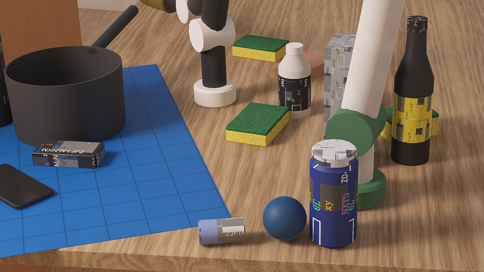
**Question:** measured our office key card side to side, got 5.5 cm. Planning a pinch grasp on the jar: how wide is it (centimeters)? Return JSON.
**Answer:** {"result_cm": 6.1}

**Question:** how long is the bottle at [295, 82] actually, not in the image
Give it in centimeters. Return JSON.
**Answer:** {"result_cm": 13.5}

